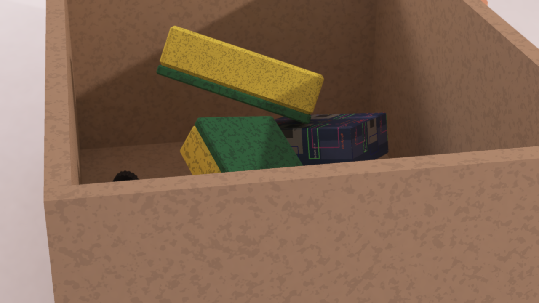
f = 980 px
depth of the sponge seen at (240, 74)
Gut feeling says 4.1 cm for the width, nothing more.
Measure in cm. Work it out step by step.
True span ~ 3.2 cm
Edges: (231, 99), (248, 50)
Apparent span = sqrt((248 - 231)**2 + (99 - 50)**2) = 52 px
Distance = focal length * true span / apparent span = 980 * 3.2 / 52 = 60.3 cm
